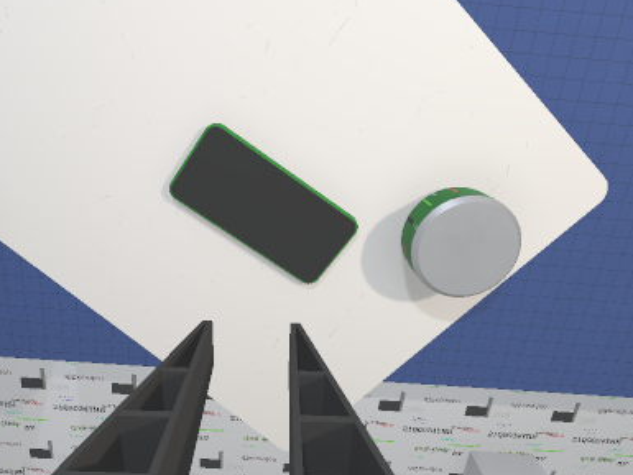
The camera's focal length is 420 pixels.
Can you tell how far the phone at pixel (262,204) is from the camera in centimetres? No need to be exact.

33

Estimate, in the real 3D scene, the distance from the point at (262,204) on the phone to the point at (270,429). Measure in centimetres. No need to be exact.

24

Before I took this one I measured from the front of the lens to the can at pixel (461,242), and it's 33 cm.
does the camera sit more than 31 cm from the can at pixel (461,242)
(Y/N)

Y

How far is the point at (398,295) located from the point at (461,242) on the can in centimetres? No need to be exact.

8

